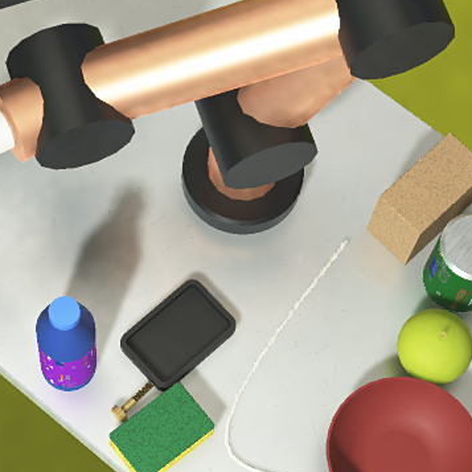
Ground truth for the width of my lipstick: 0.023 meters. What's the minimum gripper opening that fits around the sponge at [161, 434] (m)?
0.06 meters.
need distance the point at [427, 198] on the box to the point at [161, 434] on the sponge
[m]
0.36 meters.
